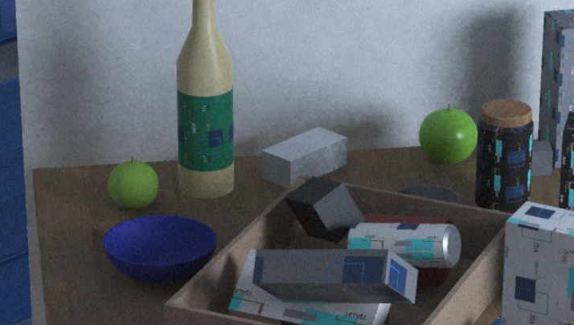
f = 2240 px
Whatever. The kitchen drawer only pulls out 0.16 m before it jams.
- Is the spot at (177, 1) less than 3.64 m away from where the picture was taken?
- yes
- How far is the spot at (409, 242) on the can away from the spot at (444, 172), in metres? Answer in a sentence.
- Taking depth into account, the spot at (409, 242) on the can and the spot at (444, 172) are 0.43 m apart.
